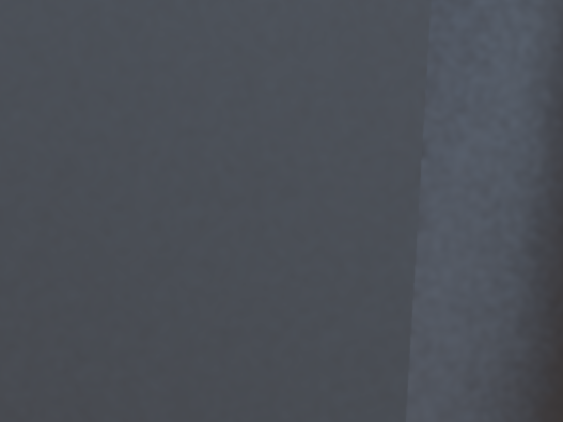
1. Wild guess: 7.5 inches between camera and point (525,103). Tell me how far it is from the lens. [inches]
20.3 inches.
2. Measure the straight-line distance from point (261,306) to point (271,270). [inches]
0.2 inches.
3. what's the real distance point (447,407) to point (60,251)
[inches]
2.4 inches.
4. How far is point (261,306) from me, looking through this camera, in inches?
18 inches.
